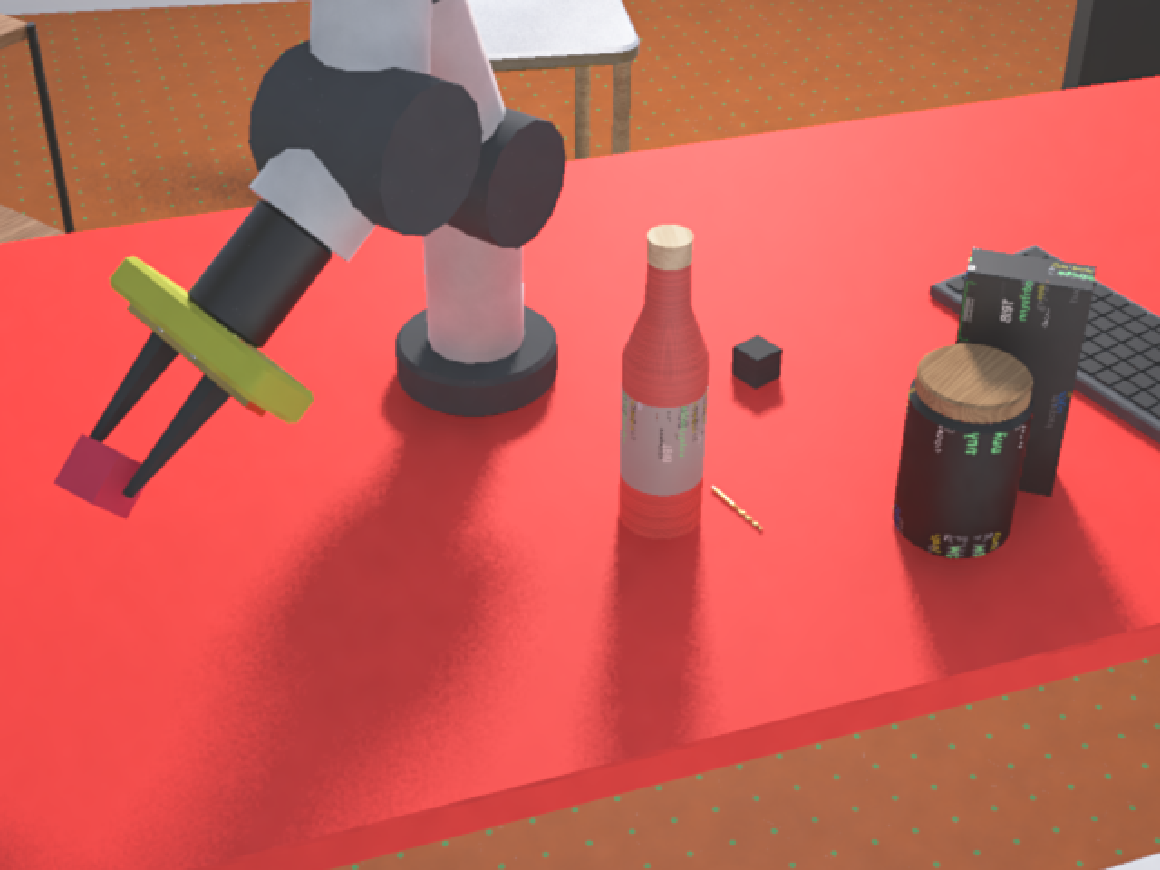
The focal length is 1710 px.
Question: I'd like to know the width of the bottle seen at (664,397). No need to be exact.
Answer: Around 6 cm, I'd say.

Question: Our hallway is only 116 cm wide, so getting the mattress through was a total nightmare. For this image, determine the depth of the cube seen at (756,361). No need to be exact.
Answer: It's roughly 136 cm from the lens.

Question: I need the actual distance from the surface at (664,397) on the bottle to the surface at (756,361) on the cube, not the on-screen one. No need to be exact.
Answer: It comes to 23 cm.

